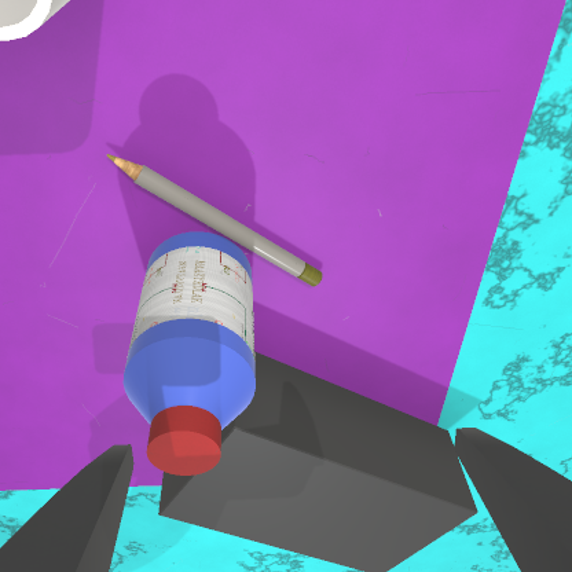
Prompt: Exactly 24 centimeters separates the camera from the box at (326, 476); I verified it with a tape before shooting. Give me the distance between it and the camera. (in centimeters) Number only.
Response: 24

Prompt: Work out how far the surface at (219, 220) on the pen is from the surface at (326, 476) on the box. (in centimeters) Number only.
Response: 12.1

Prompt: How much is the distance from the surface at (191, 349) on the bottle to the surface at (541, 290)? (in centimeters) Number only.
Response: 16.6

